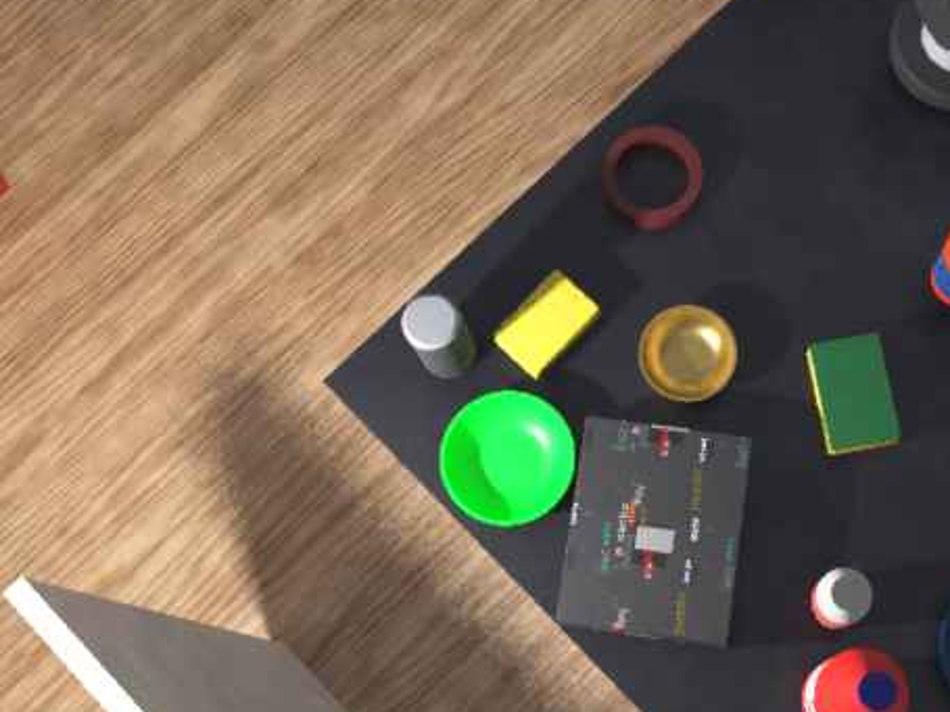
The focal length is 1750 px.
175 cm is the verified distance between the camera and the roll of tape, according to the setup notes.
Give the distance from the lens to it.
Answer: 175 cm
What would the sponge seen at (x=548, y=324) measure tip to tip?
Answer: 9 cm
